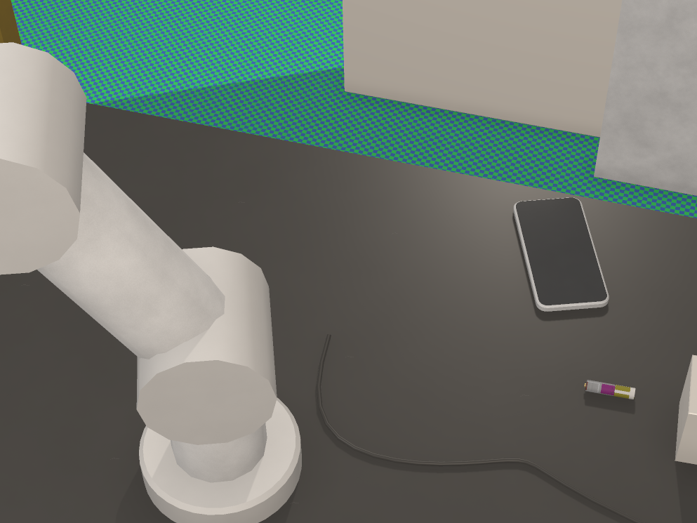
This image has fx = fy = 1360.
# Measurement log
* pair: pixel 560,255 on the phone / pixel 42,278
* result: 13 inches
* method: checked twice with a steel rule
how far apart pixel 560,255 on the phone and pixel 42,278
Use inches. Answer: 13 inches.
